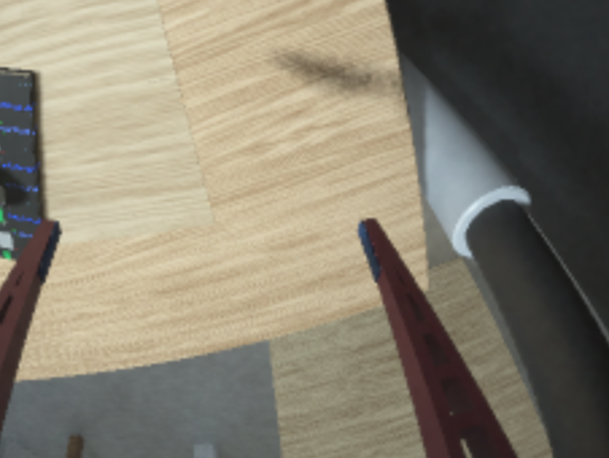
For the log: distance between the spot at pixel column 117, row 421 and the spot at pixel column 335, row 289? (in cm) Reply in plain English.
Looks like 216 cm.
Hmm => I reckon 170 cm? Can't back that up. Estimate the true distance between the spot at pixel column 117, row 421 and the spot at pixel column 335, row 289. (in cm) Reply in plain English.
The distance is about 216 cm.
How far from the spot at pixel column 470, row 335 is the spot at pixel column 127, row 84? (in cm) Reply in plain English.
About 135 cm.
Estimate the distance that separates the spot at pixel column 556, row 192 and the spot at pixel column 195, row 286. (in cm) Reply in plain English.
They're about 39 cm apart.
